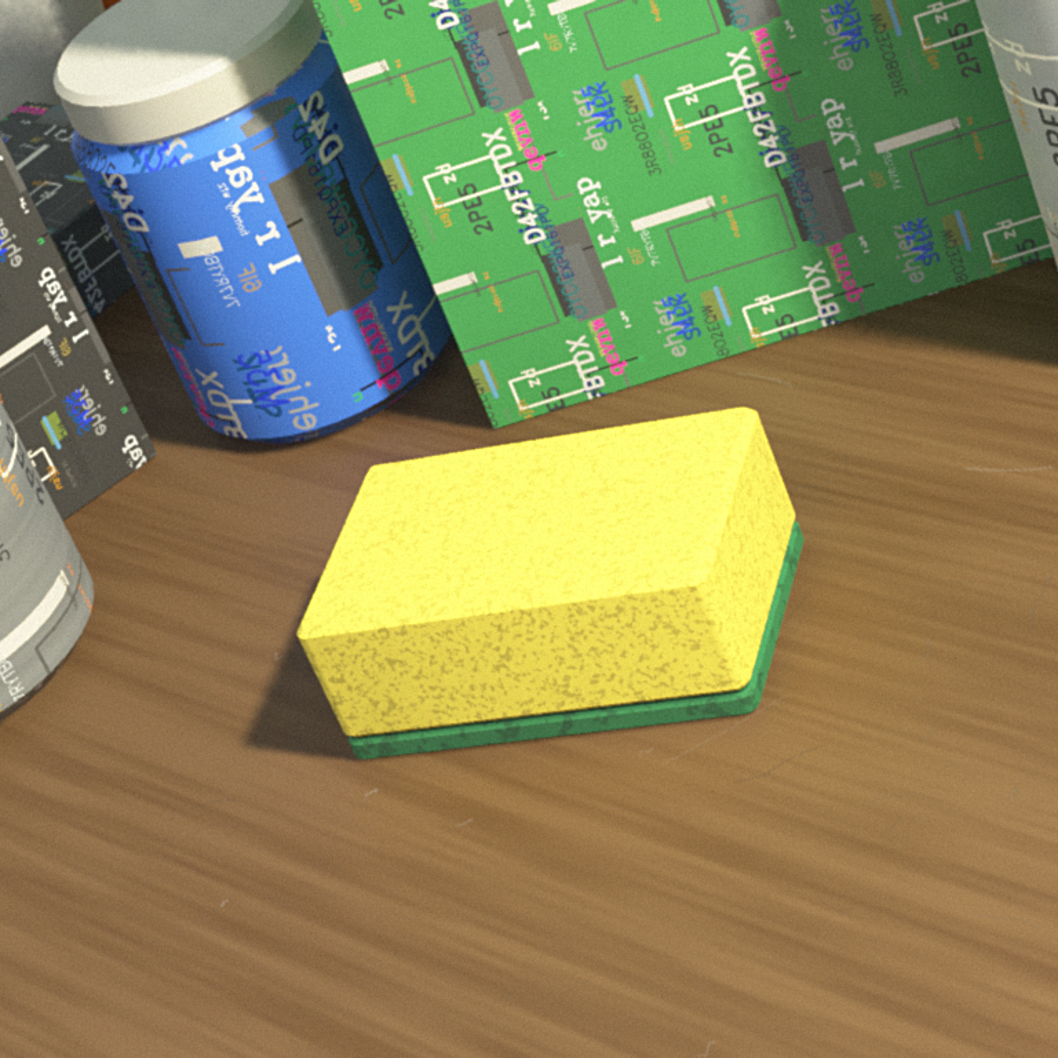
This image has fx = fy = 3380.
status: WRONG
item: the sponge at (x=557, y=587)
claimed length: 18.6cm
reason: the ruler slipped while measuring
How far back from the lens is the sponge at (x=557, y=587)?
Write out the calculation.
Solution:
True span ~ 11.4 cm
Opposite edges: (297, 631), (799, 552)
Span in pixels = sqrt((799 - 297)**2 + (631 - 552)**2) = 508 px
Distance from the camera = focal length * true span / span in pixels = 3380 * 11.4 / 508 = 75.9 cm
